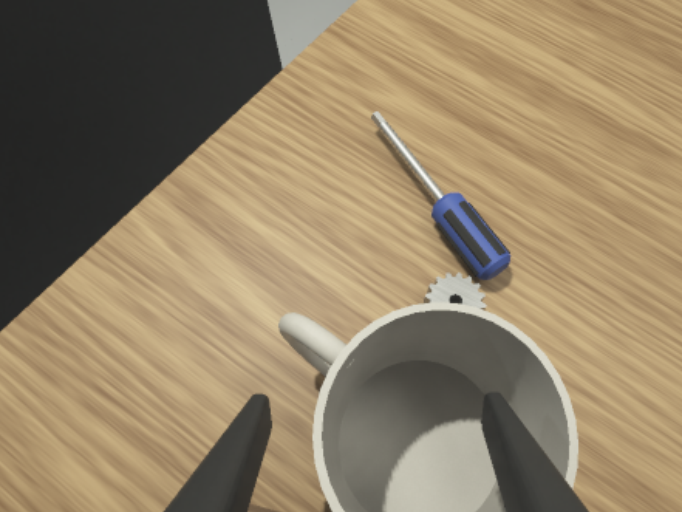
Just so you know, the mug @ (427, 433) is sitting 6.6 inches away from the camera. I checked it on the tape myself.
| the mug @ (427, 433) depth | 6.6 inches |
